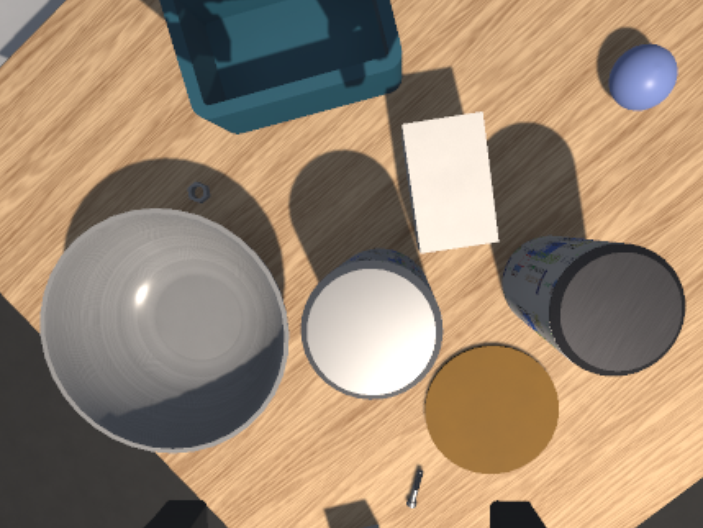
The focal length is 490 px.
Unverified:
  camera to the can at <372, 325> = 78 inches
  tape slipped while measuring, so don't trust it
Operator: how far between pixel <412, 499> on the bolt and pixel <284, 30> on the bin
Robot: approximately 13.8 inches
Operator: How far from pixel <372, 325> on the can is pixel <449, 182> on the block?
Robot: approximately 3.9 inches
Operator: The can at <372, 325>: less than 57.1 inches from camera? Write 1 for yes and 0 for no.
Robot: 1
